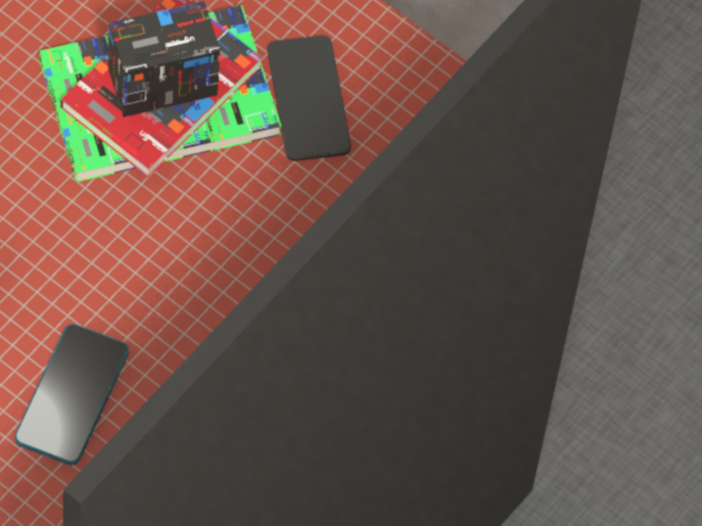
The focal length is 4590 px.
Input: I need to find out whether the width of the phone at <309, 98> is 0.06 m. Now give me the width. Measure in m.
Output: 0.07 m
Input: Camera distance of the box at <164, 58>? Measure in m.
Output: 4.63 m
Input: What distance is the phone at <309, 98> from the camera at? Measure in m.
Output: 4.76 m
